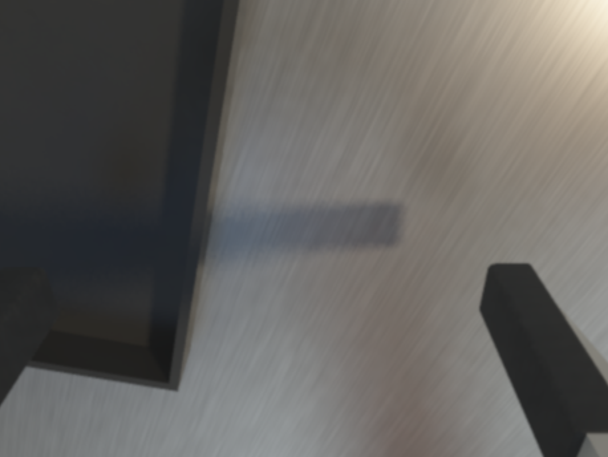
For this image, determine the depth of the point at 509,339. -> About 9.4 cm.
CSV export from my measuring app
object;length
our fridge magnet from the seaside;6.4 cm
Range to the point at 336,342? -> About 15.7 cm.
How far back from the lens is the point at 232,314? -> About 15.2 cm.
